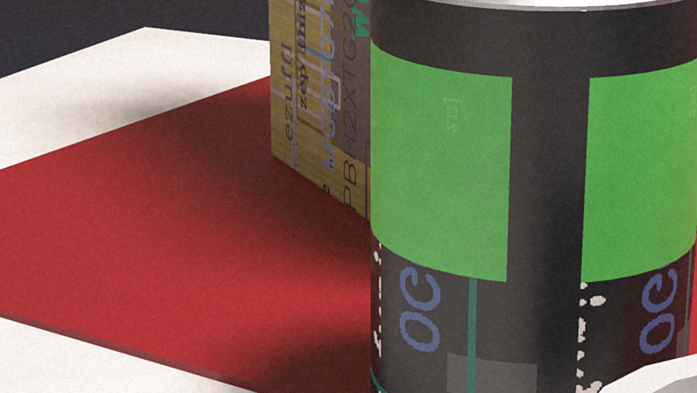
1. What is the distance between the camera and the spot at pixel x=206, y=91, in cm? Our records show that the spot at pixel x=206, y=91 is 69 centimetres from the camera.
The depth is 69 centimetres.
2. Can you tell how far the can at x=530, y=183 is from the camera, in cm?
33.4 centimetres from the camera.
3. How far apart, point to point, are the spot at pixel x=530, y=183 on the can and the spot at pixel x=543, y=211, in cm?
It comes to 0.7 centimetres.
